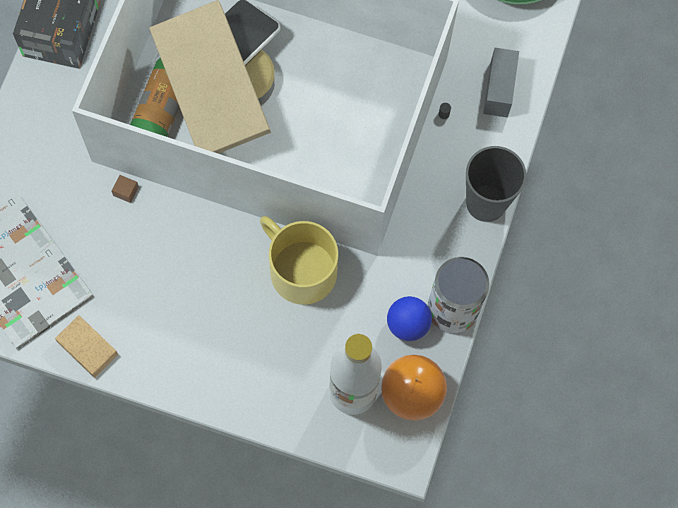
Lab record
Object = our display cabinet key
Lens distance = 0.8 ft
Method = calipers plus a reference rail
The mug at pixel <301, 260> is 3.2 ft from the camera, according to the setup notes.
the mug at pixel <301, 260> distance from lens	3.2 ft.
